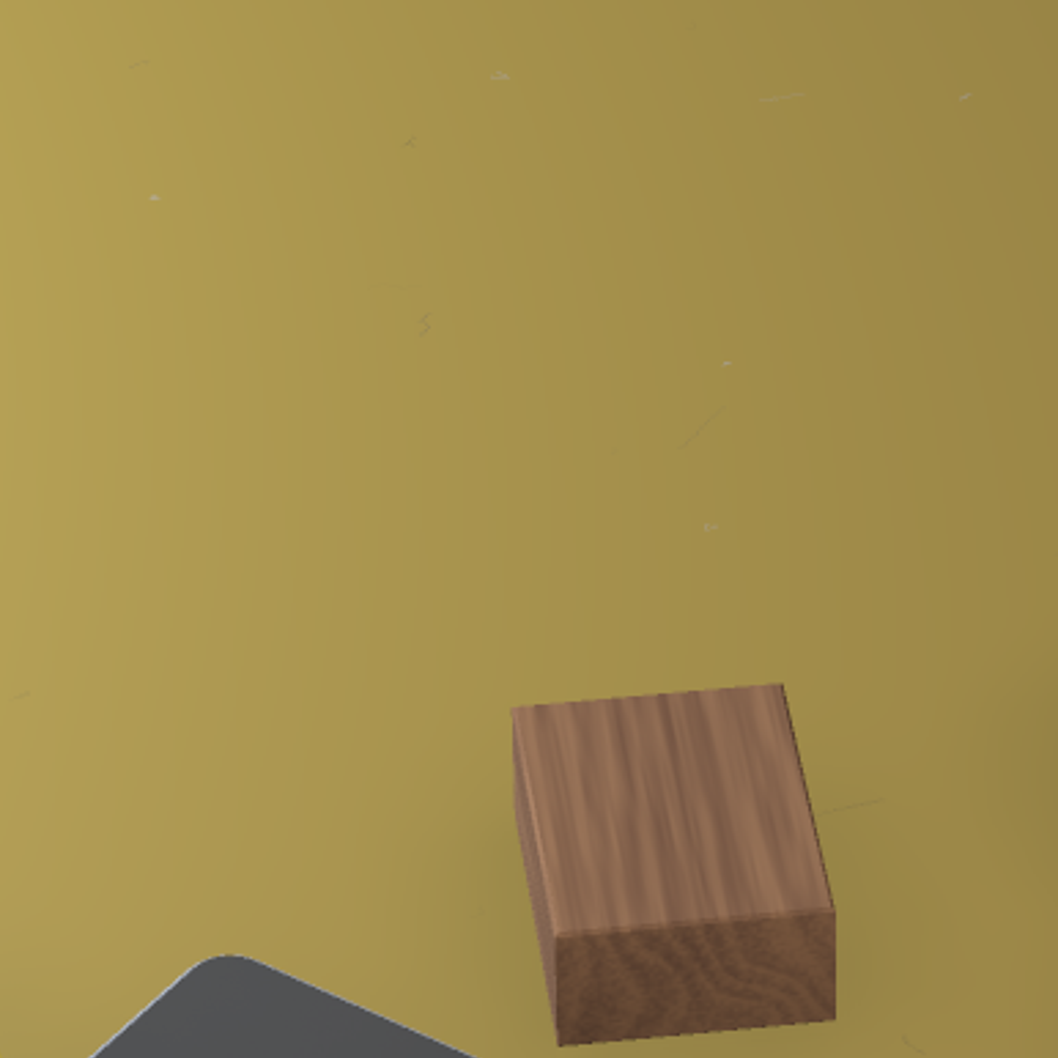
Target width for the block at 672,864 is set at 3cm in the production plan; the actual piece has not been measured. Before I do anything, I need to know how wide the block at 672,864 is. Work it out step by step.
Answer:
Depth: about 160.0 cm
Edges: (527, 877), (821, 849)
Size in the image = sqrt((821 - 527)^2 + (877 - 849)^2) = 295 px
Focal length: about 7920 px
Actual size = depth * size in the image / focal length = 160.0 * 295 / 7920 = 6.0 cm
